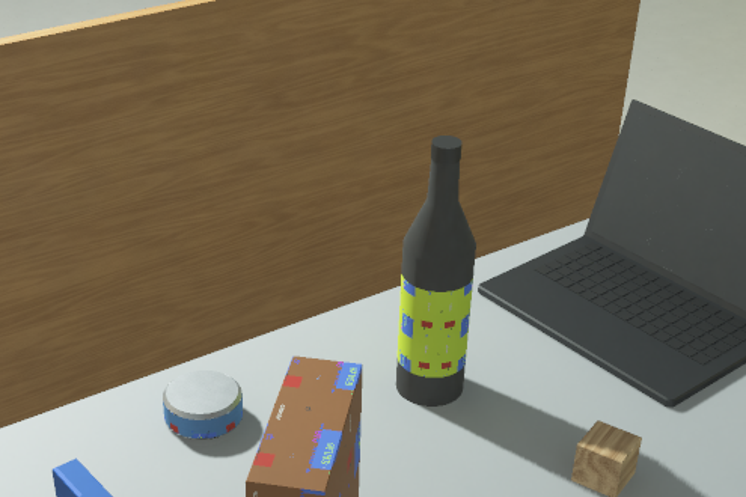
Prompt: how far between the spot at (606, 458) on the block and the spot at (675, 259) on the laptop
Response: 0.43 metres

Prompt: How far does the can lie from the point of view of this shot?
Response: 1.29 metres

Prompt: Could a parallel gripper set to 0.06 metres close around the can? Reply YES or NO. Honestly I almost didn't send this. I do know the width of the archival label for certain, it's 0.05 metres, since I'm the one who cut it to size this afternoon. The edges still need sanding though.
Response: NO

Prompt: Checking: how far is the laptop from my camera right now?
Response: 1.54 metres

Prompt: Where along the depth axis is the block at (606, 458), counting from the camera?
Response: 1.21 metres

